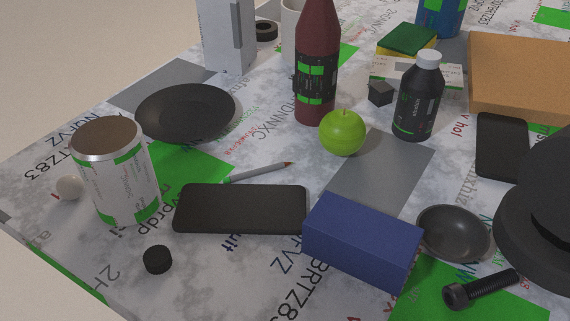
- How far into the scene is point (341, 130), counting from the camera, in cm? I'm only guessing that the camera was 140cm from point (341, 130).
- The camera is 54.5cm from point (341, 130).
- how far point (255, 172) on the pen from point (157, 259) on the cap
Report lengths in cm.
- Somewhere around 16.6cm.
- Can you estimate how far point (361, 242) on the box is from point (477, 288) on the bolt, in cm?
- About 12cm, straight-line.
